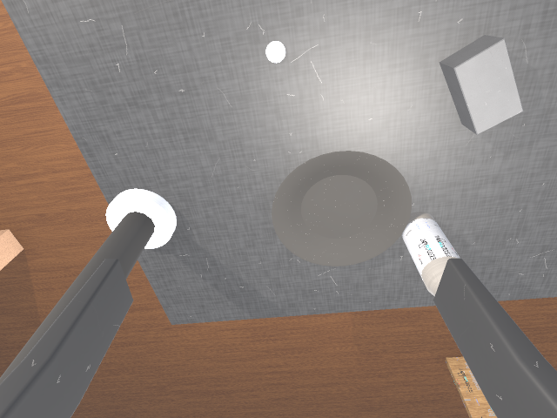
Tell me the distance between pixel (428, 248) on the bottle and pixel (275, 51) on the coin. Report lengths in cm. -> Around 27.7 cm
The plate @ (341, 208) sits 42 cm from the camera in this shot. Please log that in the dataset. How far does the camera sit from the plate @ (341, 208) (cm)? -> 42 cm
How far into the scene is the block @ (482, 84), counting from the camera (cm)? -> Around 30 cm
